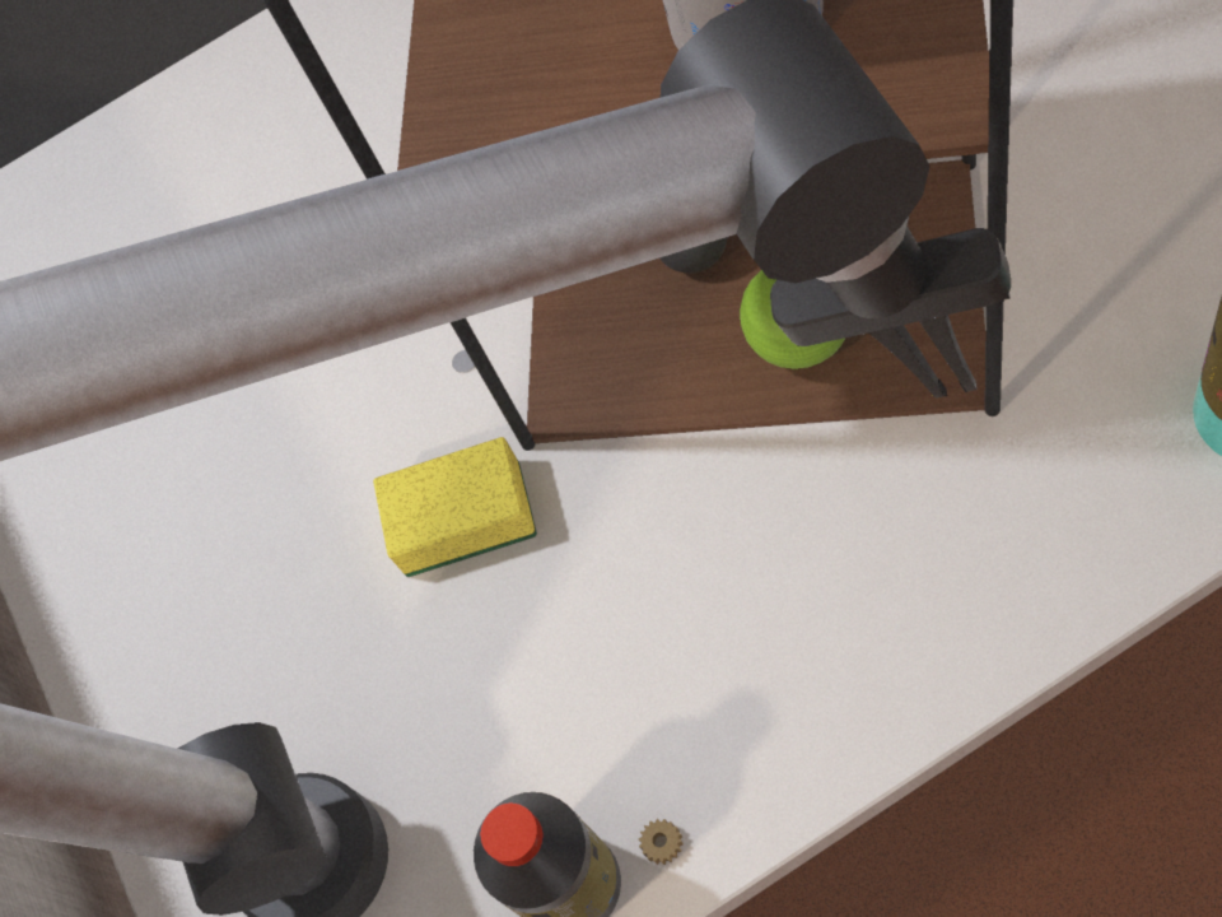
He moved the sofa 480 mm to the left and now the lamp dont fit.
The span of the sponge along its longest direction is 97 mm.
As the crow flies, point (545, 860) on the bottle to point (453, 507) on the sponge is 272 mm.
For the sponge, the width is 69 mm.
